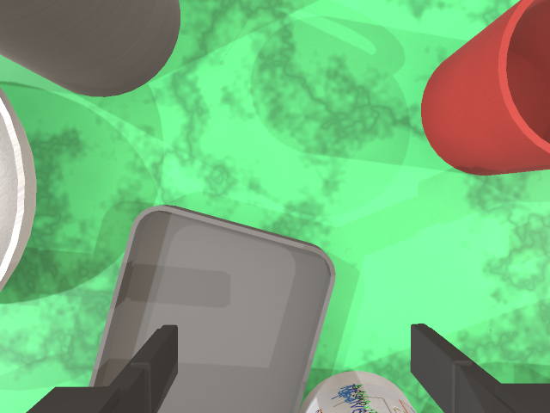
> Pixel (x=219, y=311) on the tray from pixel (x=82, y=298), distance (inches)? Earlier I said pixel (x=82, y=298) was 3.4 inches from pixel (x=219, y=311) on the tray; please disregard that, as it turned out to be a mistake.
About 3 inches apart.
